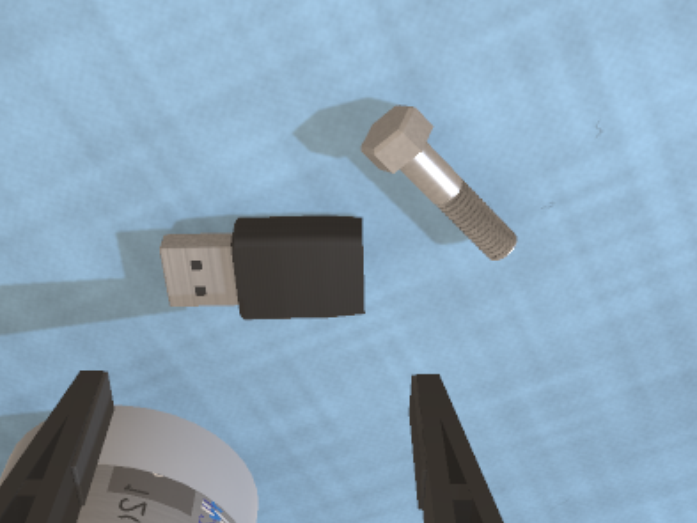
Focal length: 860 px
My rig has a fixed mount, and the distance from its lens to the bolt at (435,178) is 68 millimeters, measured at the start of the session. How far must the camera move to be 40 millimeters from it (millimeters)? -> 28
